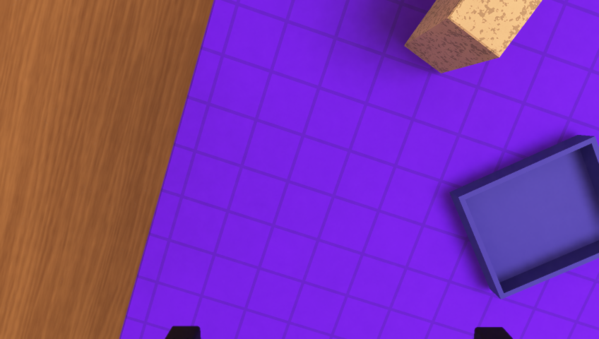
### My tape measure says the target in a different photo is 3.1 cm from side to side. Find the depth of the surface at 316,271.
about 33.1 cm

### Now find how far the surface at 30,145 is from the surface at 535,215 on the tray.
about 130.9 cm

